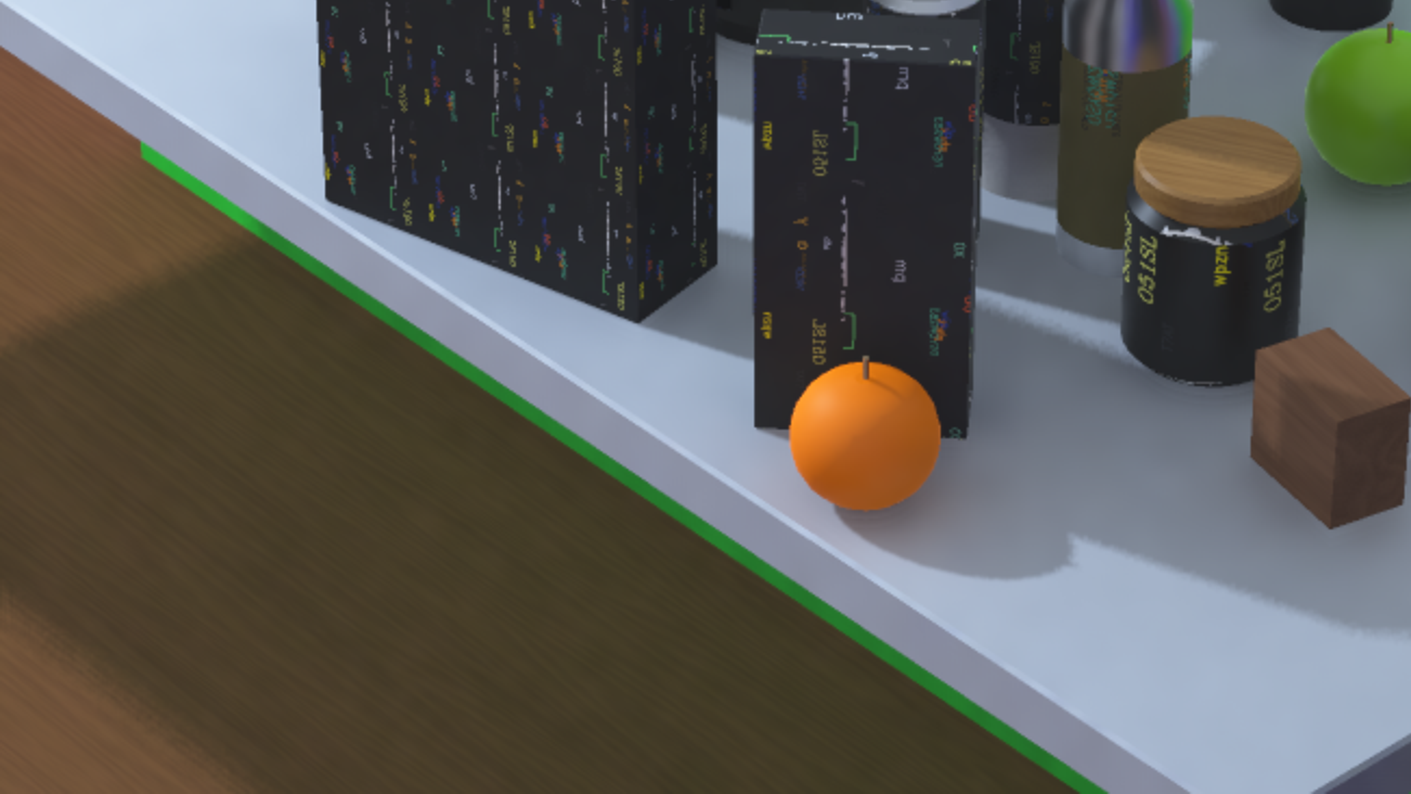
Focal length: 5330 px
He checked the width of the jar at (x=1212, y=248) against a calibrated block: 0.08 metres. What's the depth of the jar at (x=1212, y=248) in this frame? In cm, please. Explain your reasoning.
Real size = 8.0 cm (as stated)
Endpoints: (1125, 245), (1300, 256)
Size in the image = sqrt((1300 - 1125)^2 + (256 - 245)^2) = 175 px
Distance = focal length * real size / size in the image = 5330 * 8.0 / 175 = 243.7 cm
